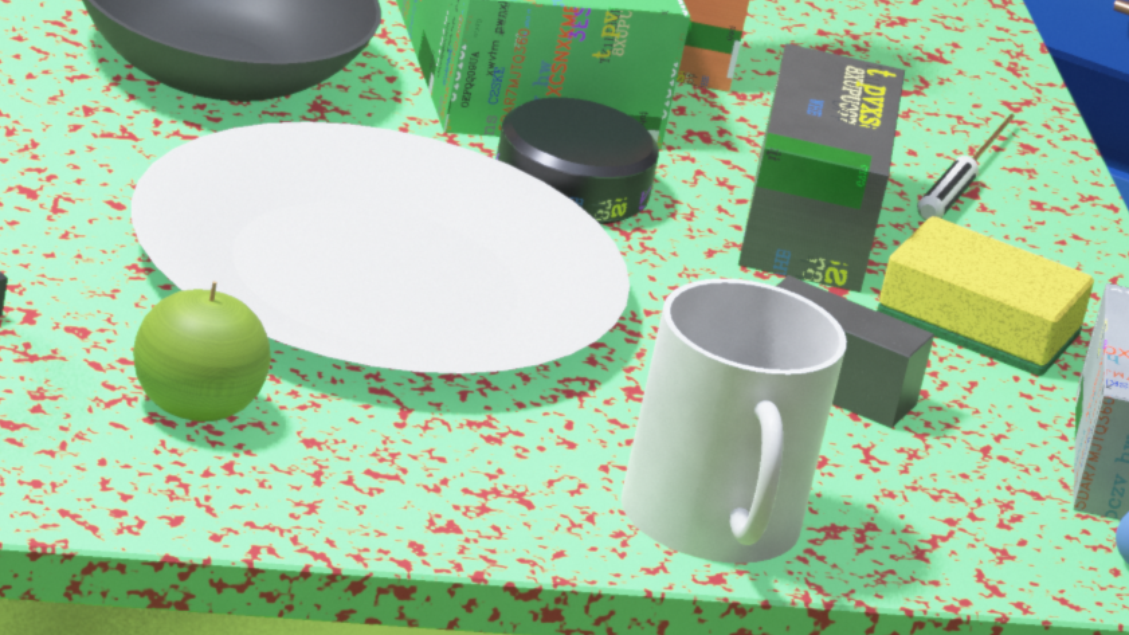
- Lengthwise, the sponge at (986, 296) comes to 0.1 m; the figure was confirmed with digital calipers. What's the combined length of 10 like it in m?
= 1
